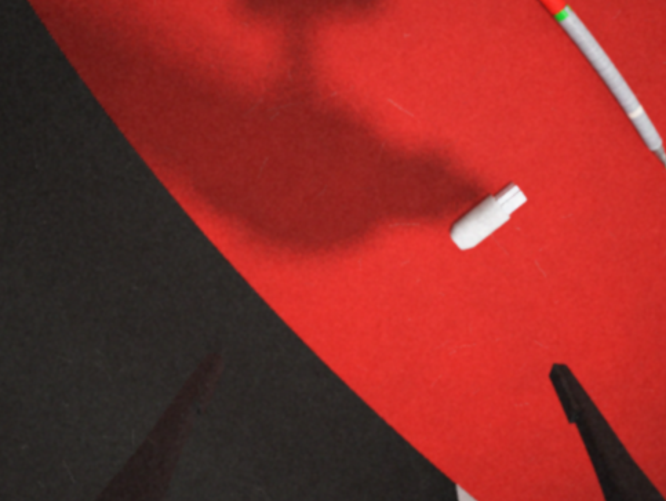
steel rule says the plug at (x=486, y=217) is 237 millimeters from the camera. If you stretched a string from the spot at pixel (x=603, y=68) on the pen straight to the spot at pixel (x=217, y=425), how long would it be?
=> about 680 millimeters
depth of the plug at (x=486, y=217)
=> 237 millimeters
